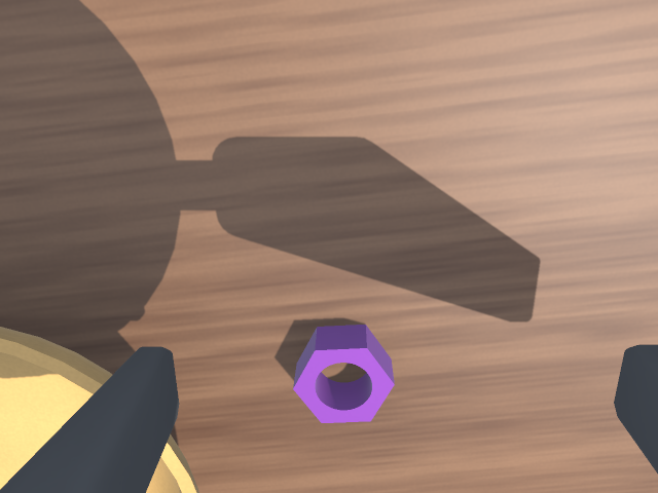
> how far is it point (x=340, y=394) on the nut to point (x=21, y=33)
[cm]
9.9 centimeters
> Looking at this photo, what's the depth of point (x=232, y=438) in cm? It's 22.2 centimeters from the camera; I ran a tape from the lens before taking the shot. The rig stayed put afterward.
22.2 centimeters
